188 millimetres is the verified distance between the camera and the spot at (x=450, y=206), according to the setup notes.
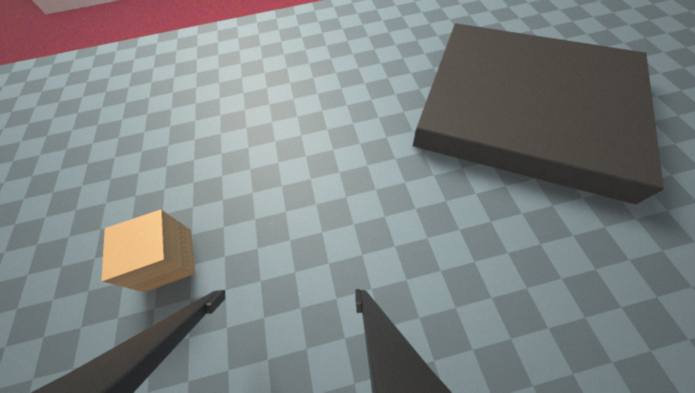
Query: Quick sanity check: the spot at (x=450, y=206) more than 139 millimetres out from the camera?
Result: yes
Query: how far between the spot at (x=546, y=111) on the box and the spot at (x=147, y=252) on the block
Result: about 262 millimetres
